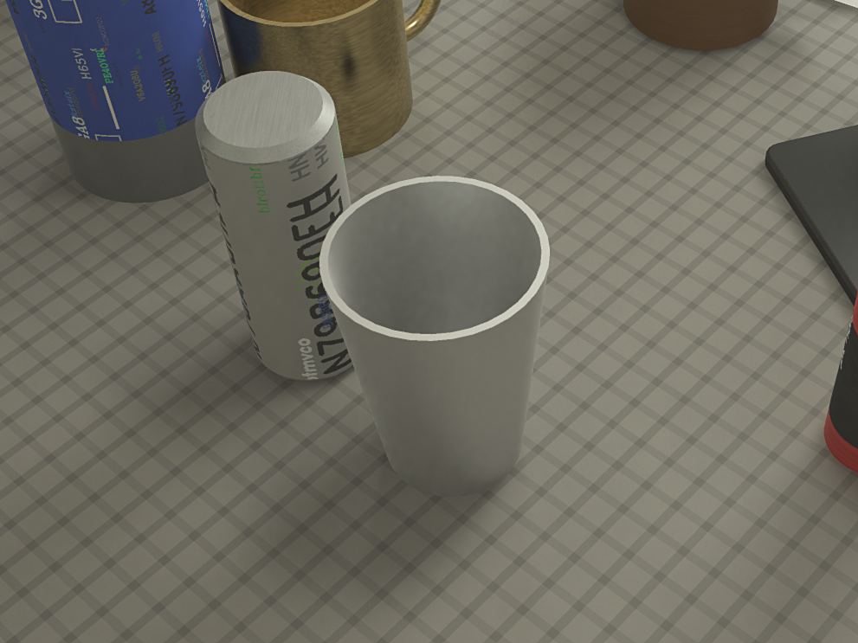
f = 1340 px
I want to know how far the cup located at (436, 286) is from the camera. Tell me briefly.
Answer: 54 centimeters from the camera.
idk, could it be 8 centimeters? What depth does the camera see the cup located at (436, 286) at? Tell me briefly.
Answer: Depth: 54 centimeters.
